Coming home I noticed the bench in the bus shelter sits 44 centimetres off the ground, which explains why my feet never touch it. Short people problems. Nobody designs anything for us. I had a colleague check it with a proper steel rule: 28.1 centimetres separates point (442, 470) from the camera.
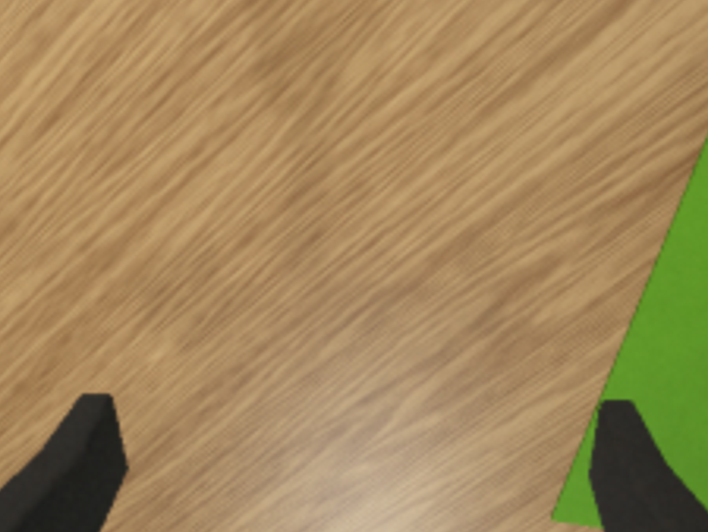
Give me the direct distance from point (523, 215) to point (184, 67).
10.4 centimetres
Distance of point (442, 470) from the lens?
28.1 centimetres
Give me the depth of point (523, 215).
23.4 centimetres
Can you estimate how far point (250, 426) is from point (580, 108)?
14.8 centimetres
